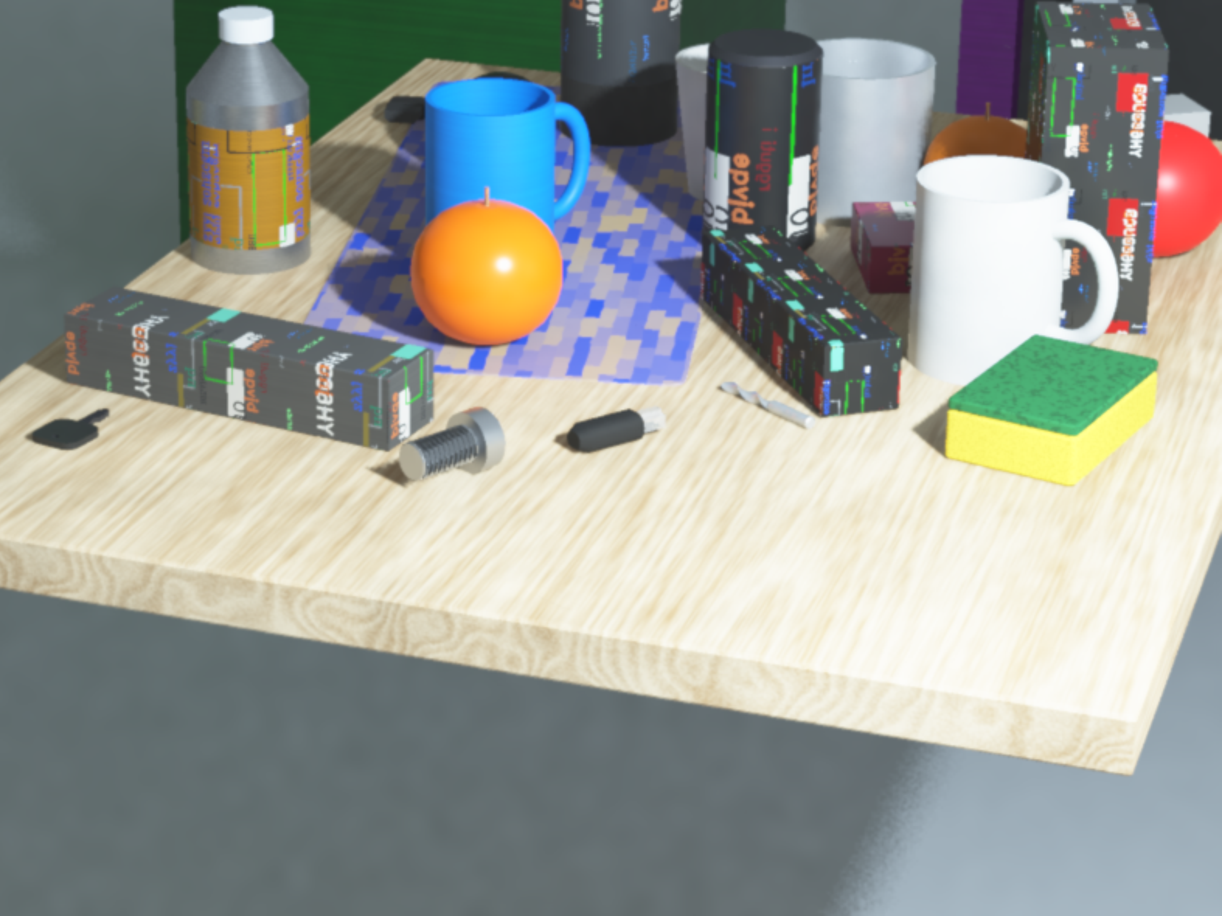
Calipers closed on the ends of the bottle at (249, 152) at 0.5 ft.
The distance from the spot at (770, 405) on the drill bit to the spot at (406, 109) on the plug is 1.7 ft.
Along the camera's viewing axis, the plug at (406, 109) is 7.1 ft out.
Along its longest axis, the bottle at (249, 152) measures 0.5 ft.
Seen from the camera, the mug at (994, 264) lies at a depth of 5.7 ft.
